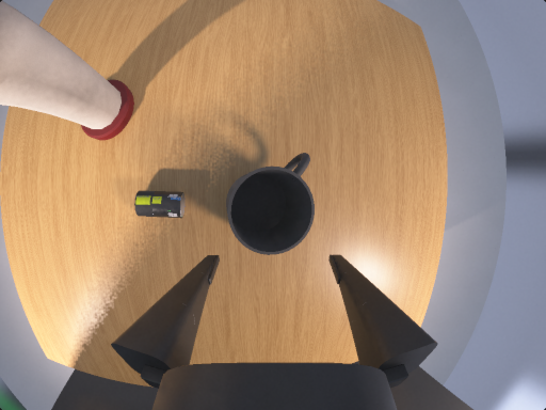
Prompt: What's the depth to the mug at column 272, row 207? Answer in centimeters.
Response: 29.1

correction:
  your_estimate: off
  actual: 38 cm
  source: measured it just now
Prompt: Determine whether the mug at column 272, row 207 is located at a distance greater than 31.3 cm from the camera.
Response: Yes.

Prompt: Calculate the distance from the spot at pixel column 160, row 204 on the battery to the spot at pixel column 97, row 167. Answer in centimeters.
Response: 17.1

